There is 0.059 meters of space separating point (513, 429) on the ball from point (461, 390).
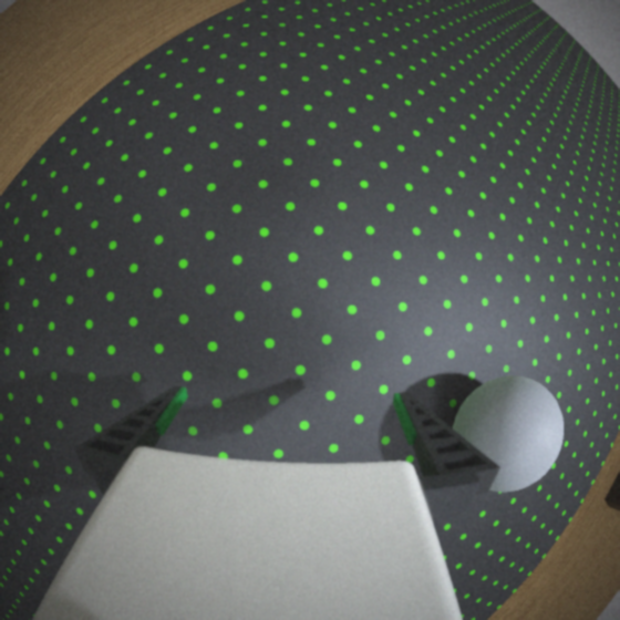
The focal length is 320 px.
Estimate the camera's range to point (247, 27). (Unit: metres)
0.188

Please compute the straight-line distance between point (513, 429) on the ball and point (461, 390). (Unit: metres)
0.059

